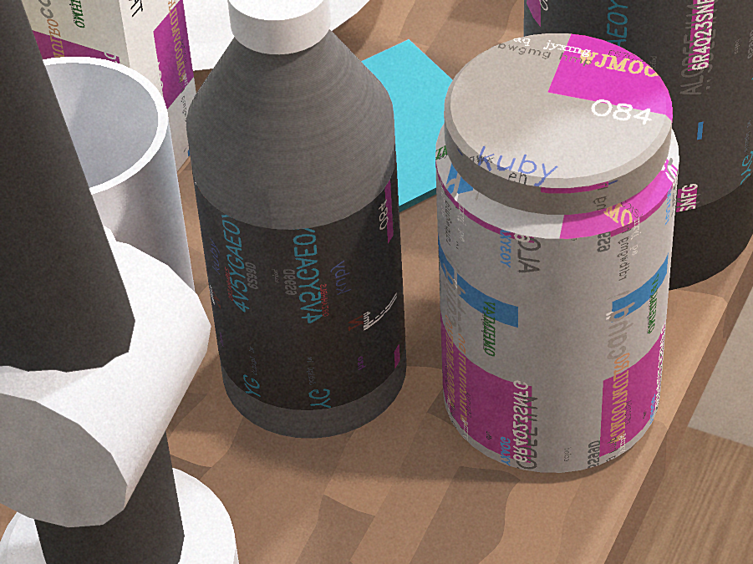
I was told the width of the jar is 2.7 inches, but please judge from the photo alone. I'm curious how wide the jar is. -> 2.9 inches
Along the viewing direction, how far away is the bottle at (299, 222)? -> 26.4 inches
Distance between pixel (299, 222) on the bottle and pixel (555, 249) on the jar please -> 3.2 inches
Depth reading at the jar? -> 25.6 inches
